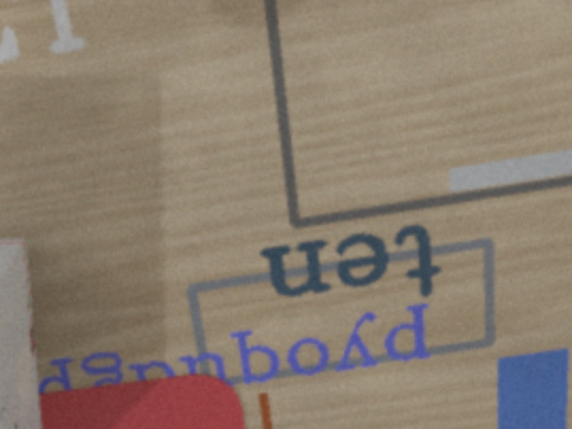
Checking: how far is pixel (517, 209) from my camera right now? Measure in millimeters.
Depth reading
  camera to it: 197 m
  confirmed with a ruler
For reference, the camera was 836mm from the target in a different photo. Roughly 197mm. The 197 m figure must have the wrong number or unit.
